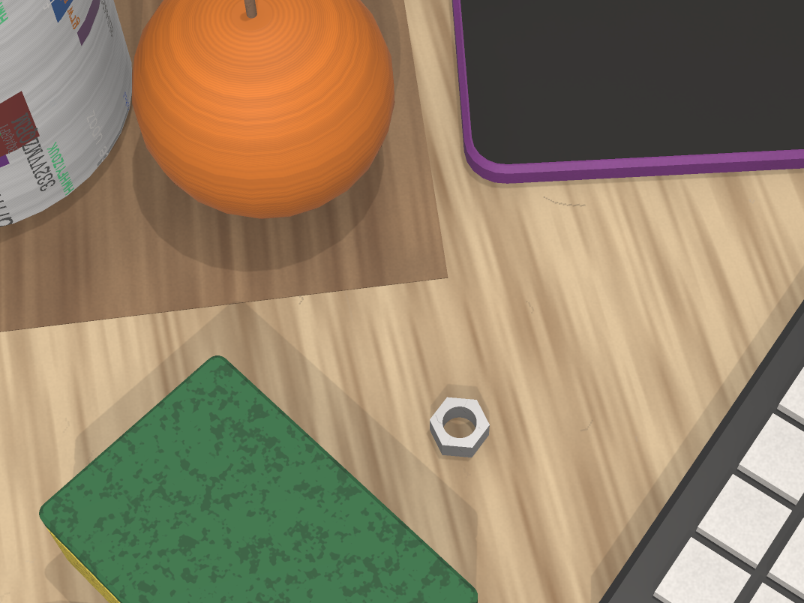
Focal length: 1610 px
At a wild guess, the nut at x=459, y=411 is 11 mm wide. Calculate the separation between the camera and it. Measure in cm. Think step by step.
Actual span ≈ 1.4 cm
Edge pixels: (430, 424), (488, 429)
Span in pixels = sqrt((488 - 430)^2 + (429 - 424)^2) = 58 px
Distance = focal length * actual span / span in pixels = 1610 * 1.4 / 58 = 38.9 cm
